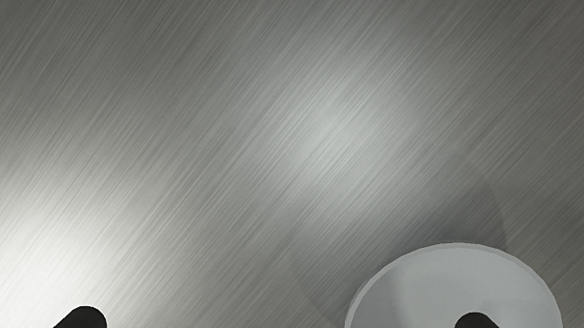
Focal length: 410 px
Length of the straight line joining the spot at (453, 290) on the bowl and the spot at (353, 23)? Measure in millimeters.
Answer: 177
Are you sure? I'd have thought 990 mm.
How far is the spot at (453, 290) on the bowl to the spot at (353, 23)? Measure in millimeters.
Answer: 177
